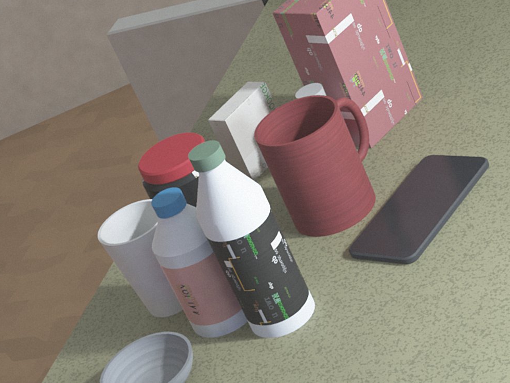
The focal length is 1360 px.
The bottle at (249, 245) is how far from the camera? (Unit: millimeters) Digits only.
1196
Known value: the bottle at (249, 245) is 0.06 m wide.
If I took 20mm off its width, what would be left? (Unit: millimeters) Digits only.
40
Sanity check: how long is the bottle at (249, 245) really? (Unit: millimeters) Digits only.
189
